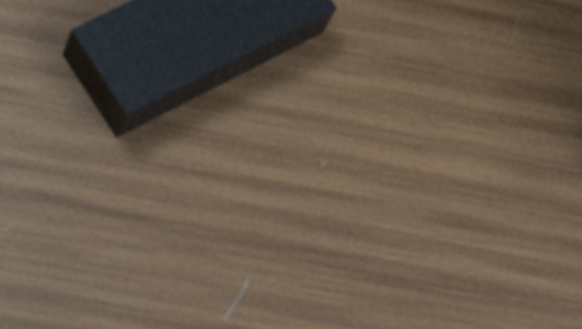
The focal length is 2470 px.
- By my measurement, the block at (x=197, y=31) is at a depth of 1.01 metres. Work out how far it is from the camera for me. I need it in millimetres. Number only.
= 1010
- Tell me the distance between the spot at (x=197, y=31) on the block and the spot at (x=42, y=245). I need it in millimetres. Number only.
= 109
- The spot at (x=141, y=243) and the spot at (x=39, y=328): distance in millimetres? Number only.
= 56
